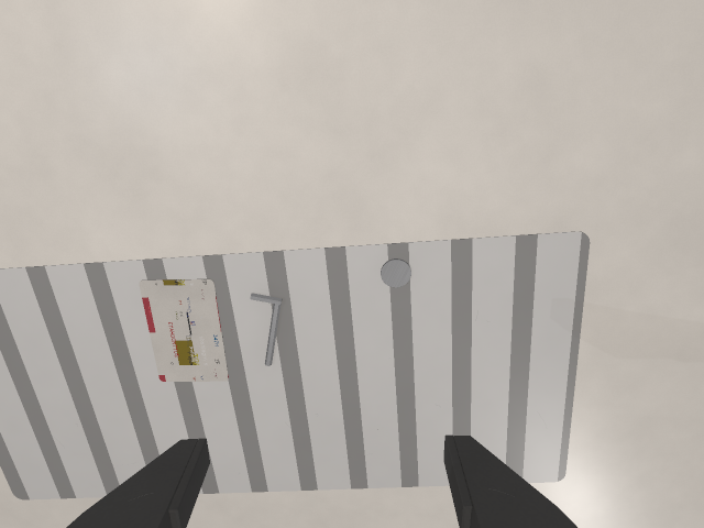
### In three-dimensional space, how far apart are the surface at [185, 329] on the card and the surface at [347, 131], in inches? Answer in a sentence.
I'd say 7.3 inches.

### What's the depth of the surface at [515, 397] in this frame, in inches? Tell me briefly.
Close to 15.2 inches.

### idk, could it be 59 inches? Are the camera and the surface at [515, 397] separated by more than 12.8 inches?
yes

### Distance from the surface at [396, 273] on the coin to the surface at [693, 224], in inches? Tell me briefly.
roughly 7.7 inches

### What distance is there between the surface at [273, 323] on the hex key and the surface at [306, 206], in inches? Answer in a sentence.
It's about 3.6 inches.

